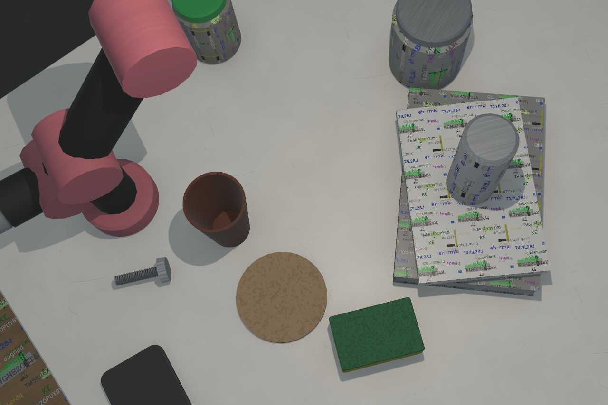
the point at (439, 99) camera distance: 87.6 centimetres
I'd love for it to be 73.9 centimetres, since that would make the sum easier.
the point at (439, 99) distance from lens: 87.6 centimetres
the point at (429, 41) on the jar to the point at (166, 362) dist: 45.1 centimetres
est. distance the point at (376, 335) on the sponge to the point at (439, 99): 28.4 centimetres
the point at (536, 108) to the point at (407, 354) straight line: 31.9 centimetres
